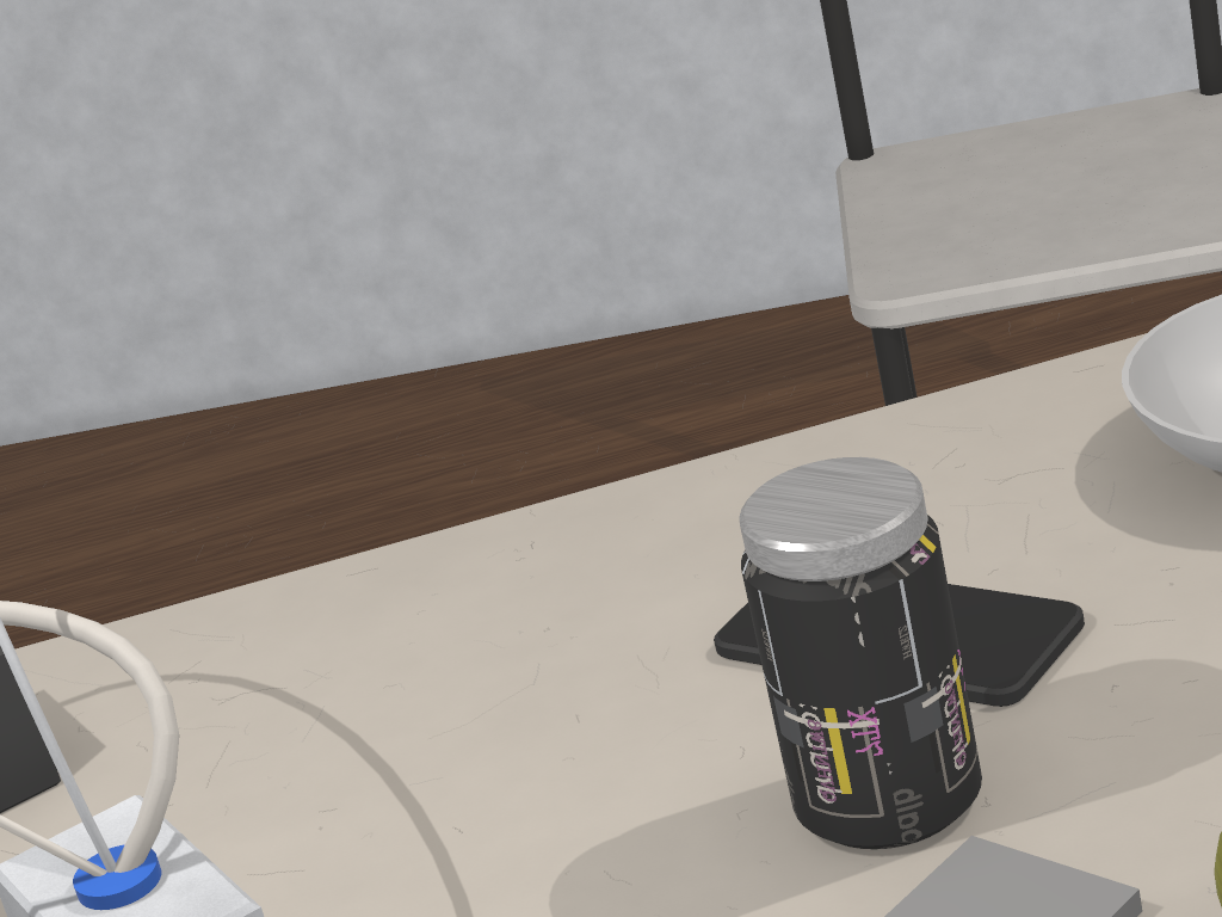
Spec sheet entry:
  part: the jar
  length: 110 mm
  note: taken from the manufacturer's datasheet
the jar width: 54 mm
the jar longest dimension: 110 mm
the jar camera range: 736 mm
